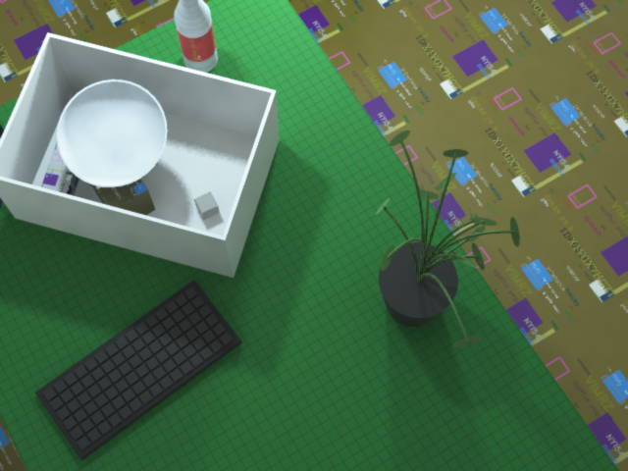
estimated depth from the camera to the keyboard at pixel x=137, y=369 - 1.6 metres.
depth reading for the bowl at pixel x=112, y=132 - 1.6 metres.
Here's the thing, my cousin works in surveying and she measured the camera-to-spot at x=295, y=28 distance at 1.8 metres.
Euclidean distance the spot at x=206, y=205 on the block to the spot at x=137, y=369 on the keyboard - 0.3 metres.
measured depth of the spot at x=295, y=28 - 1.8 metres.
